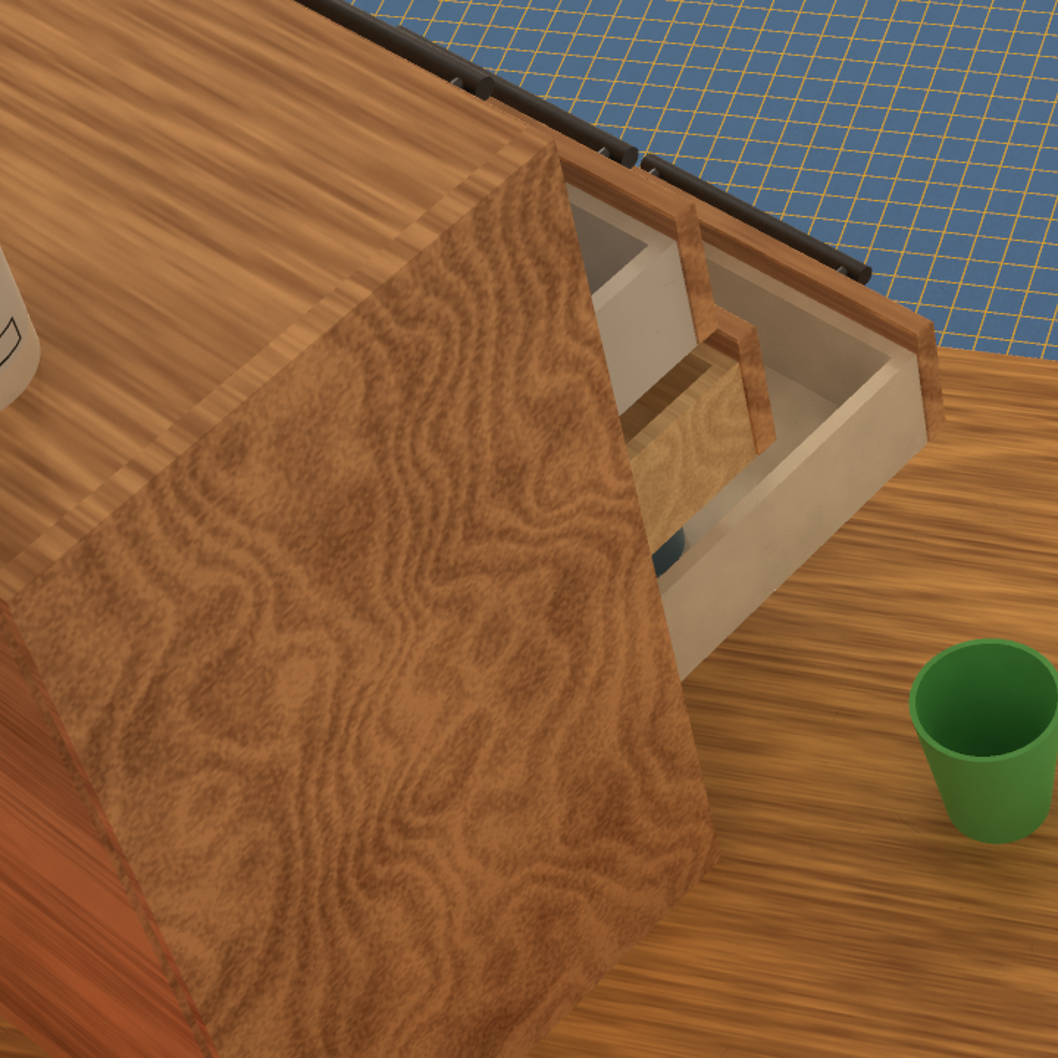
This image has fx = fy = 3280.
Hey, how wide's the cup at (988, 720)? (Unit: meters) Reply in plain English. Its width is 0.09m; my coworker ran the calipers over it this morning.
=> The true width of the cup at (988, 720) is 0.09m.
